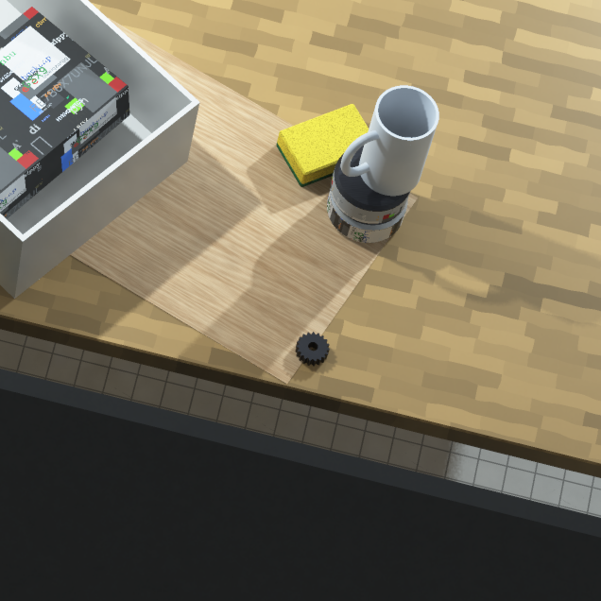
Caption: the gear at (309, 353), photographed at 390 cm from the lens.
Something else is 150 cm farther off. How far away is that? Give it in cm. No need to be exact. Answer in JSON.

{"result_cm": 540}

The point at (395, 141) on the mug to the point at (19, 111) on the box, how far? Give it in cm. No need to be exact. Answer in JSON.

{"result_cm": 41}

